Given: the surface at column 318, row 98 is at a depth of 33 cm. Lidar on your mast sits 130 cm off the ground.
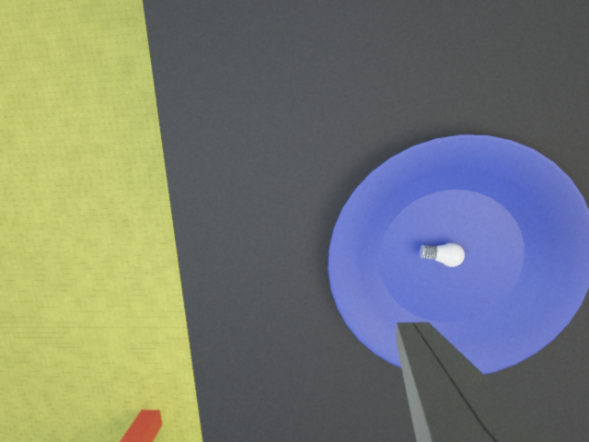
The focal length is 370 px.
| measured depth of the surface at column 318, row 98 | 33 cm. |
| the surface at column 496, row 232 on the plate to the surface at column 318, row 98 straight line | 20.1 cm. |
